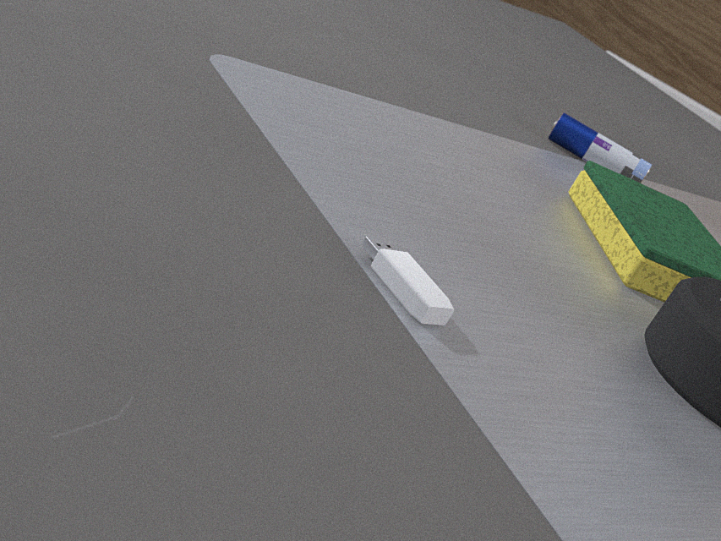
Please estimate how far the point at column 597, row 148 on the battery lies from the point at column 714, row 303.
270 mm

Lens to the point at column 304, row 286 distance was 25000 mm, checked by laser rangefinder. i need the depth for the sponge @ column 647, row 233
560 mm

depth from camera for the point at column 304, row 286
Roughly 385 mm. The 25000 mm figure must have the wrong number or unit.

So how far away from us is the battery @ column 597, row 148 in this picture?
725 mm

